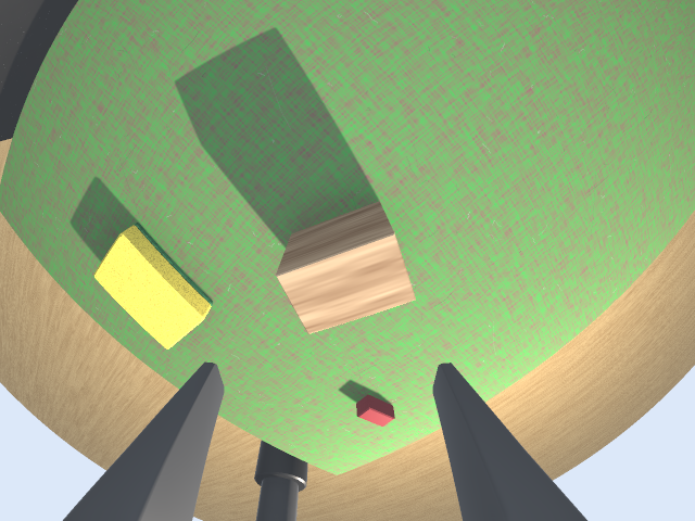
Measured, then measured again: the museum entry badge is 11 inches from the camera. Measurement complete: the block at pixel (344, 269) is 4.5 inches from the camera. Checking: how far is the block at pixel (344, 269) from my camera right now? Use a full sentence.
The camera depth at the block at pixel (344, 269) is 4.5 inches.

